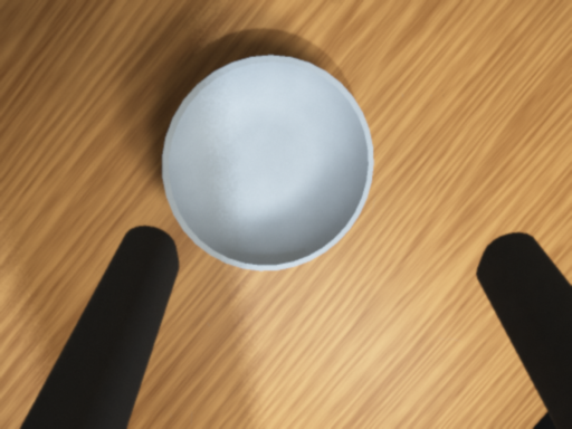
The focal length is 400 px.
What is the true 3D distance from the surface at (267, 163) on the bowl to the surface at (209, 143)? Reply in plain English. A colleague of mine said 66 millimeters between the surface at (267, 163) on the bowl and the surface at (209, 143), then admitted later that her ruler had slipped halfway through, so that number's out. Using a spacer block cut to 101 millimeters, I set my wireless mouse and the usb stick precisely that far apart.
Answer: A straight line from the surface at (267, 163) on the bowl to the surface at (209, 143) would be 34 millimeters long.
